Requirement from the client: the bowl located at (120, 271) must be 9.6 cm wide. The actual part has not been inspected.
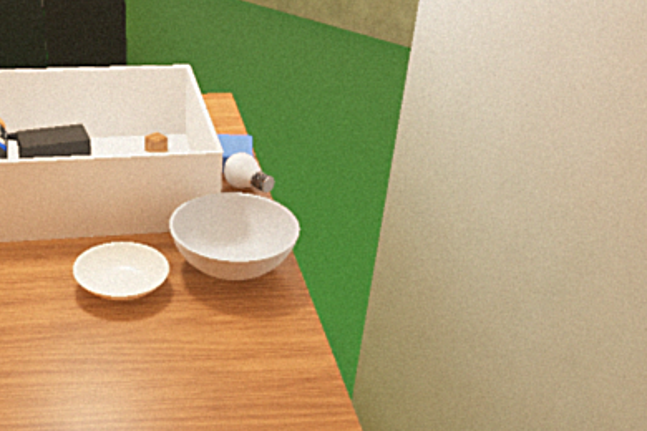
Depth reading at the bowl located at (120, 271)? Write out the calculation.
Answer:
Real span ≈ 11.7 cm
Edge pixels: (73, 271), (166, 271)
Apparent span = 166 − 73 = 93 px
Focal length ≈ 900 px
Depth = focal length × real span / apparent span = 900 × 11.7 / 93 = 113.2 cm
